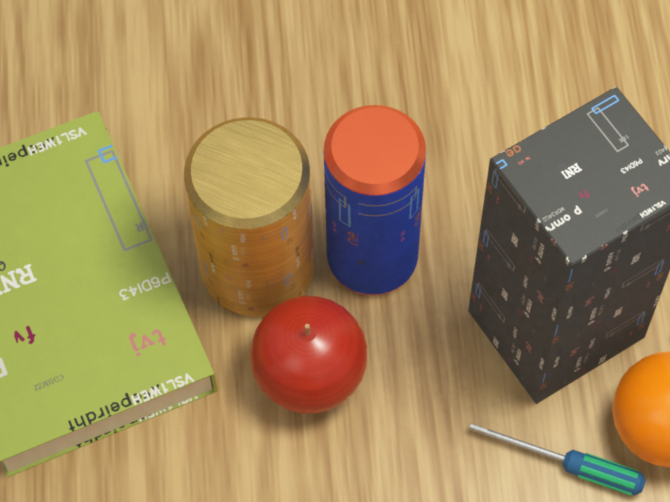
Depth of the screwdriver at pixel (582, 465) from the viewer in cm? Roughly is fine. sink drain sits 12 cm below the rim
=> 98 cm
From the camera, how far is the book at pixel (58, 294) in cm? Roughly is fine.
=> 101 cm
